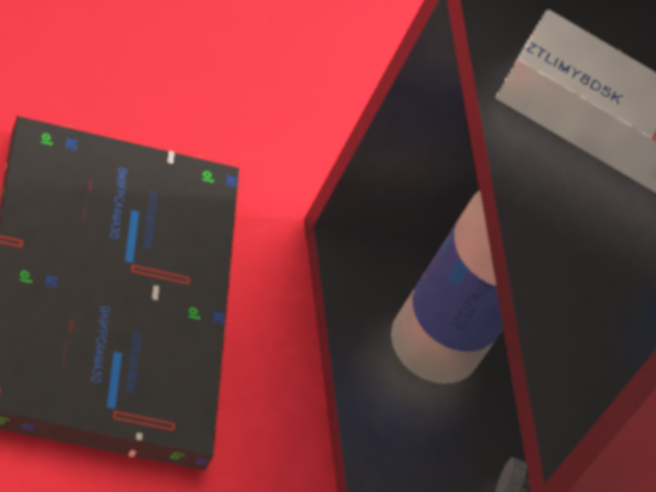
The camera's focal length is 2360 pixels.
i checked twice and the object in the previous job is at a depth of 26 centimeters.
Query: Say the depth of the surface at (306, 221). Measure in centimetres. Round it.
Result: 154
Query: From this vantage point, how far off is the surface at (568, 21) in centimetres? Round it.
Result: 128
